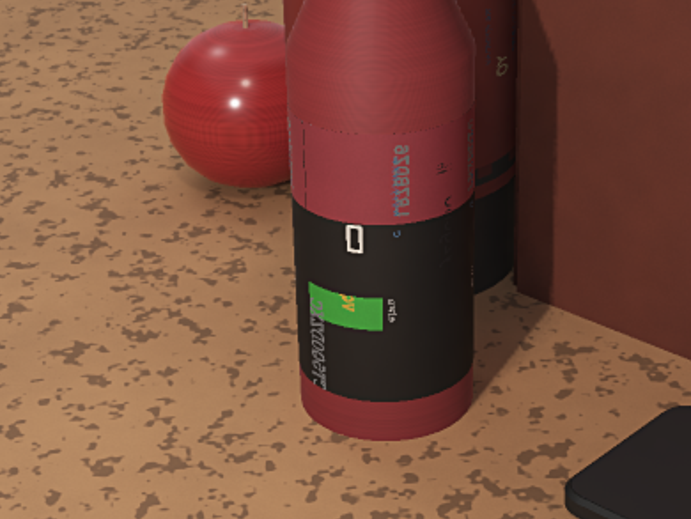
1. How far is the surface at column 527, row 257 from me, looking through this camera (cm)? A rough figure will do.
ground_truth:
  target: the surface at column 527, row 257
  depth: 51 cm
51 cm.
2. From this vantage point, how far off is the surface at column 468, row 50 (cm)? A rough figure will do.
Roughly 41 cm.
